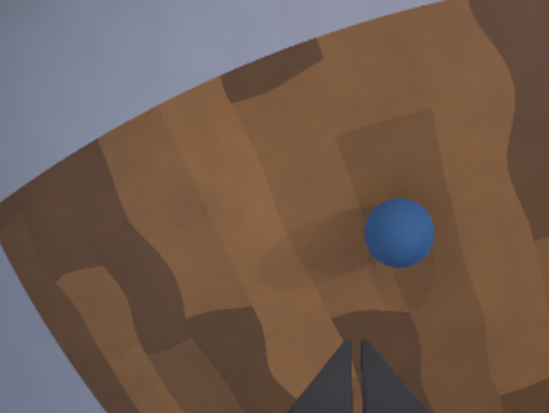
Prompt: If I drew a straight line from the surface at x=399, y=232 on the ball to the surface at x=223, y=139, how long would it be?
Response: 0.126 m.

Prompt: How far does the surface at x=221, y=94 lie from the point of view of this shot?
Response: 0.272 m.

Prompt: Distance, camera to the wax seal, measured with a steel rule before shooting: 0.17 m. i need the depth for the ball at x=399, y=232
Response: 0.236 m.

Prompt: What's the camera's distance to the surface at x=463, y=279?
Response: 0.279 m.

